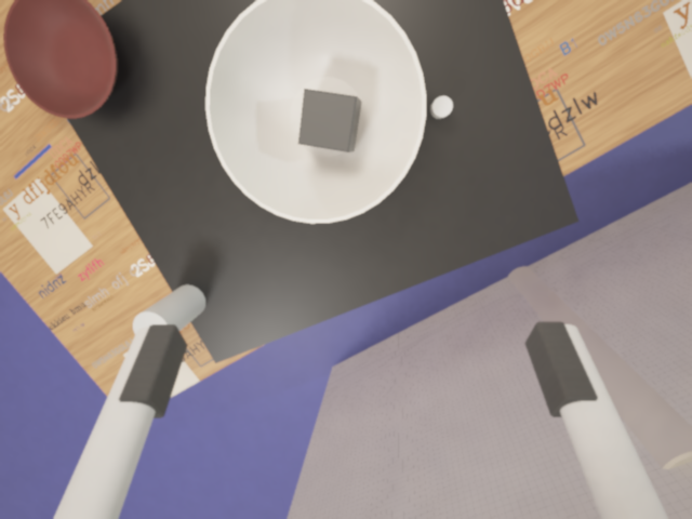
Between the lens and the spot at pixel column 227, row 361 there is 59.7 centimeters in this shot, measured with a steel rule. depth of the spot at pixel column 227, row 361 59.7 centimeters
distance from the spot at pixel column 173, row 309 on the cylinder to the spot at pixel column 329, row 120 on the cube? 30.7 centimeters
